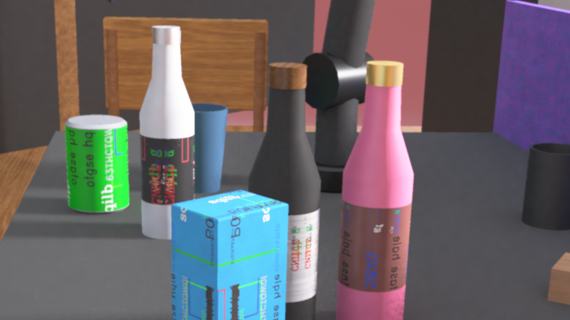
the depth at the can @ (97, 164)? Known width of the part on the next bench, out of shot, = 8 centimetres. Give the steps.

Physical span ≈ 11.9 cm
Edges: (95, 115), (98, 214)
Span in the image = √((98 - 95)² + (214 - 115)²) = 99 px
Focal length ≈ 960 px
Distance = focal length · physical span / span in the image = 960 · 11.9 / 99 = 115.4 cm
